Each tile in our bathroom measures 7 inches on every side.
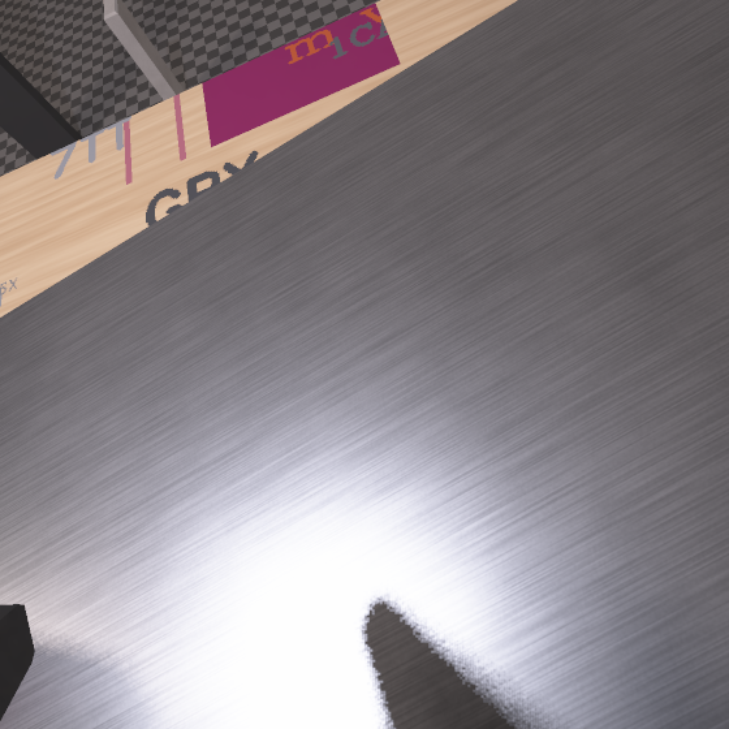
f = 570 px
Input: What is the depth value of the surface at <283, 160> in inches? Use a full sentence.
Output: The distance between the lens and the surface at <283, 160> is 9 inches.
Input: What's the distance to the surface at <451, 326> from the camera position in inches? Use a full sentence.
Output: The range from the camera to the surface at <451, 326> is 7 inches.
